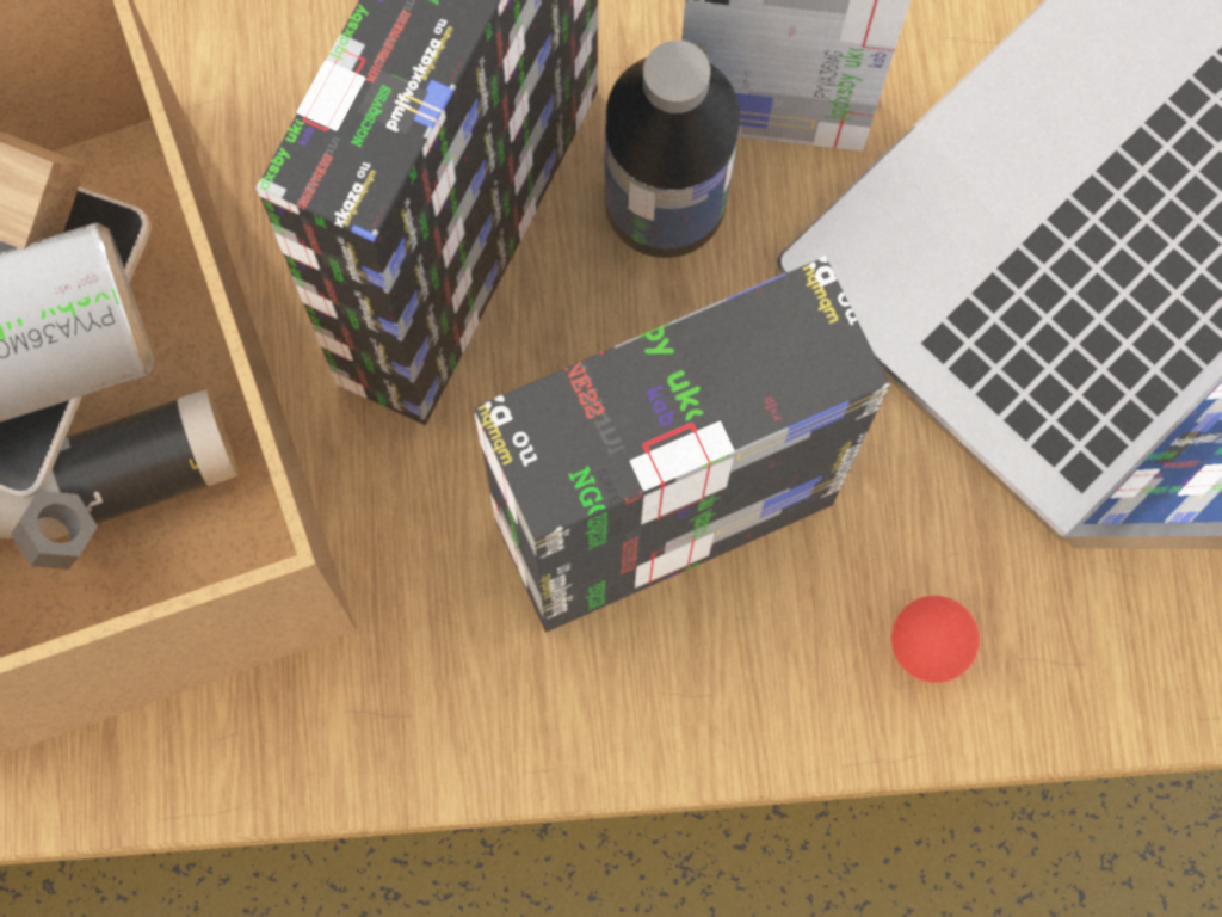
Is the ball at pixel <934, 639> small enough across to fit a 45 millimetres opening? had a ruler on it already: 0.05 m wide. no
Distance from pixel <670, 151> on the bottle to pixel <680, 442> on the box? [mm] 228 millimetres
